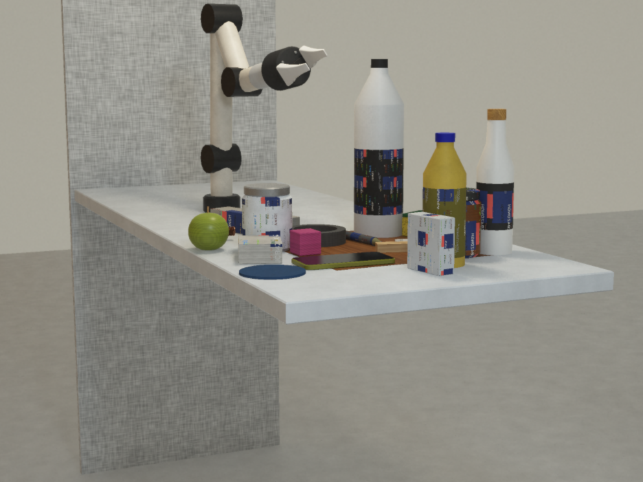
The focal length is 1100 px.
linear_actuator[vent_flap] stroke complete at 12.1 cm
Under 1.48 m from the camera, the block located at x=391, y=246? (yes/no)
No.
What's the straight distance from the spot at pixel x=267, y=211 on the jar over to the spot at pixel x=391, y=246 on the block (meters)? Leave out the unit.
0.21
